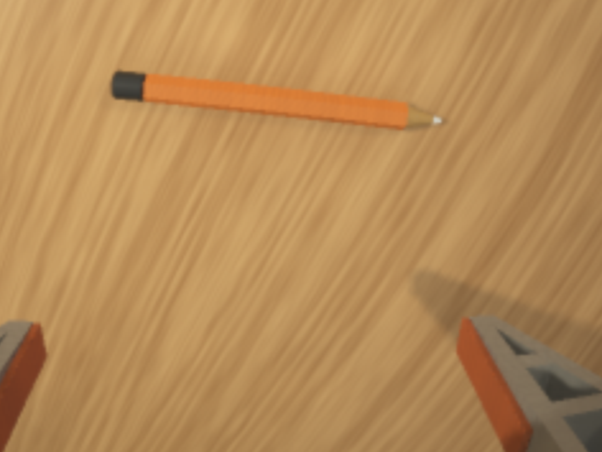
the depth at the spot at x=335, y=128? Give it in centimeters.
21.6

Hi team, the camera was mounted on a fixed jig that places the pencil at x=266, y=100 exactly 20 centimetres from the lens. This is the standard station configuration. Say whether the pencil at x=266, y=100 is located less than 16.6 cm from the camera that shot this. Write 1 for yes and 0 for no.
0

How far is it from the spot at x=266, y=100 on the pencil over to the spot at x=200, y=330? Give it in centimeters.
10.2

